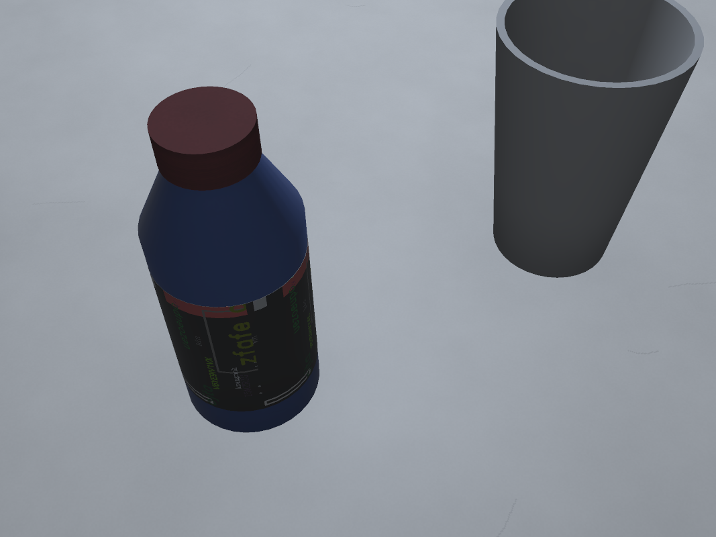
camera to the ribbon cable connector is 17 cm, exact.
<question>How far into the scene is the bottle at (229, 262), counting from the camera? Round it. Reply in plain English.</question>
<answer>23 cm from the camera.</answer>
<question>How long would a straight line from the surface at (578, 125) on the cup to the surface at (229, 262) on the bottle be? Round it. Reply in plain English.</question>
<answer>13 cm or so.</answer>
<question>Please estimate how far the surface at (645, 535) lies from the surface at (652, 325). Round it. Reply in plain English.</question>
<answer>About 9 cm.</answer>
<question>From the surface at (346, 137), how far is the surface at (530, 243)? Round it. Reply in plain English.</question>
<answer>~12 cm</answer>
